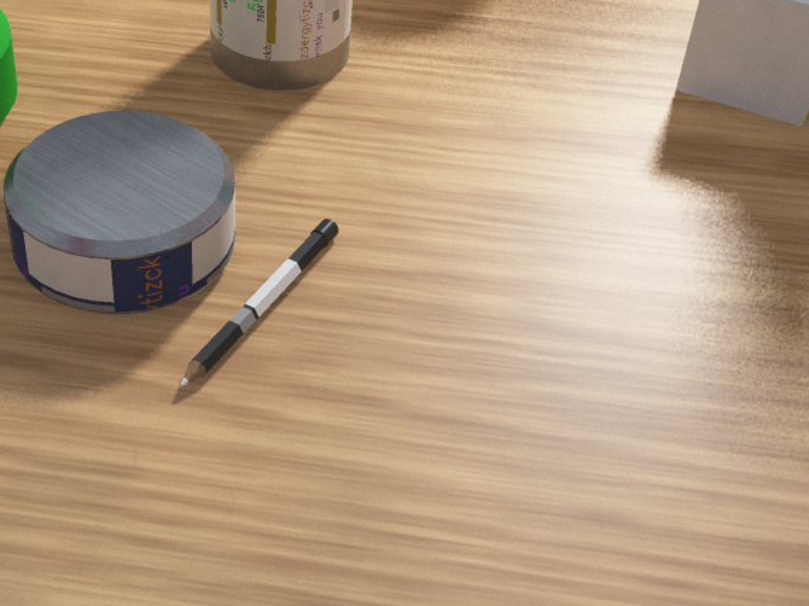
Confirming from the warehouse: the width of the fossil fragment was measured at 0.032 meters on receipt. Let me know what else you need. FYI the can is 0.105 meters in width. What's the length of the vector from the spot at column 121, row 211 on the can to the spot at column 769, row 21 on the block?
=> Approx. 0.363 meters
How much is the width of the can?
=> 0.105 meters
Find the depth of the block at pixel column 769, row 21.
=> Approx. 0.757 meters
